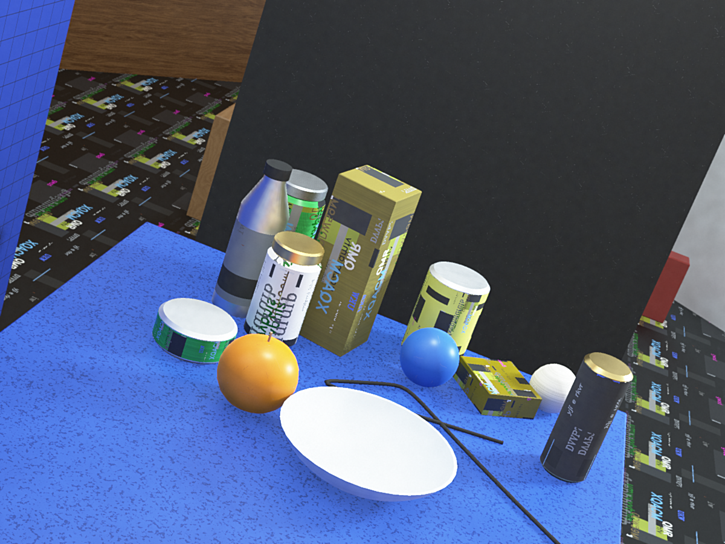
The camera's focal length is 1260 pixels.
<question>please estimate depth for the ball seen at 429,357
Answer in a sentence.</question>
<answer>The depth at the ball seen at 429,357 is 137.5 centimeters.</answer>
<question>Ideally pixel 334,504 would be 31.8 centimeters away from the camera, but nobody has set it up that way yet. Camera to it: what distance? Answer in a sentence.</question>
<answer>Measured from the camera, pixel 334,504 is 114.3 centimeters away.</answer>
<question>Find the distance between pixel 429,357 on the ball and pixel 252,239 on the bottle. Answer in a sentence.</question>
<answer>A straight line from pixel 429,357 on the ball to pixel 252,239 on the bottle would be 23.3 centimeters long.</answer>
